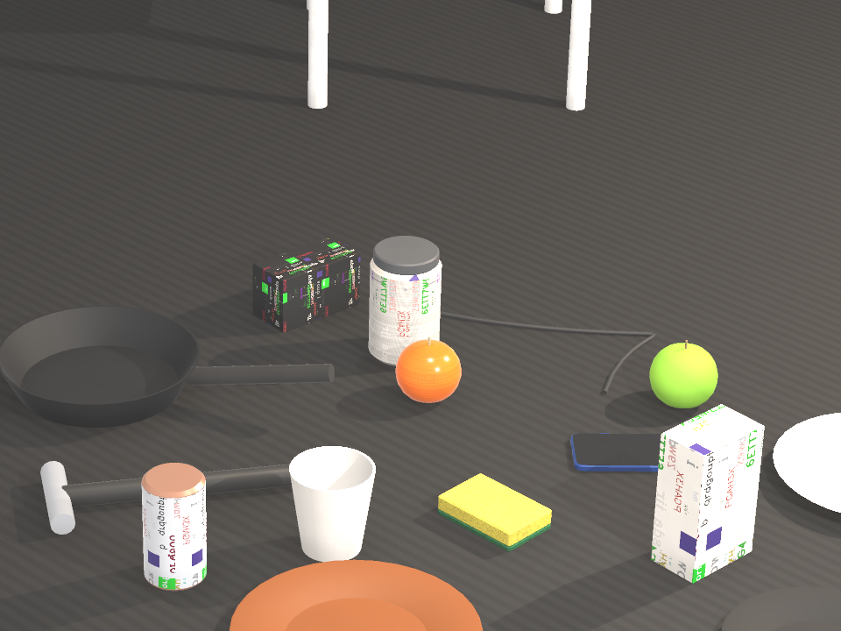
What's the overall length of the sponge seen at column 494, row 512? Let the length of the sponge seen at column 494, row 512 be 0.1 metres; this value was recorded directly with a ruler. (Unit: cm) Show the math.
Physical size = 10.0 cm, as given
There's nothing to calculate: the length is 10.0 cm.
